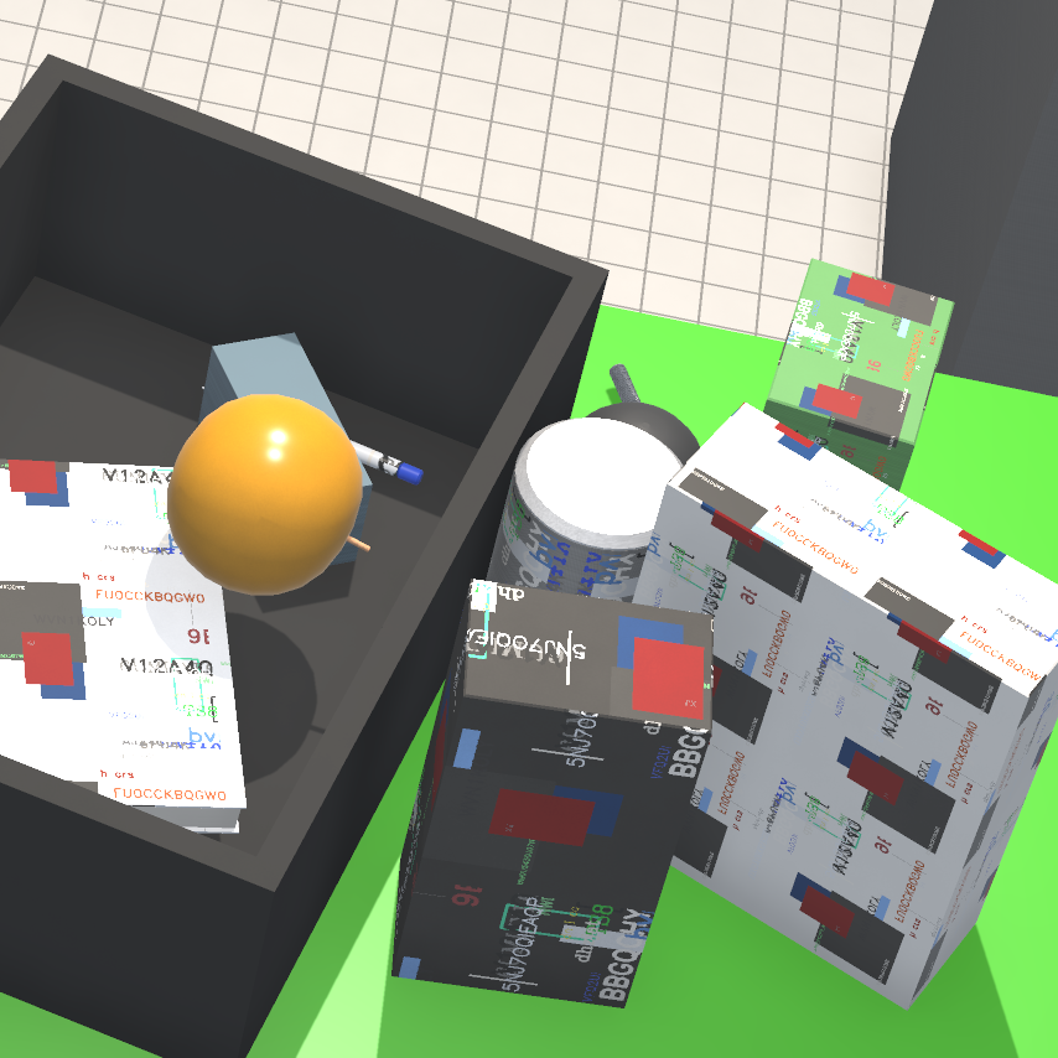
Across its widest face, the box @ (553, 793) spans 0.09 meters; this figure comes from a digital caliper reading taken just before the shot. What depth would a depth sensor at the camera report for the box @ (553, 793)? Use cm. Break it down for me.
Physical size ≈ 9.0 cm, as given
Opposite edges: (424, 763), (680, 827)
Size in pixels = √((680 − 424)² + (827 − 763)²) = 264 px
Focal length ≈ 4640 px
Distance from the camera = focal length × physical size / size in pixels = 4640 × 9.0 / 264 = 158.2 cm
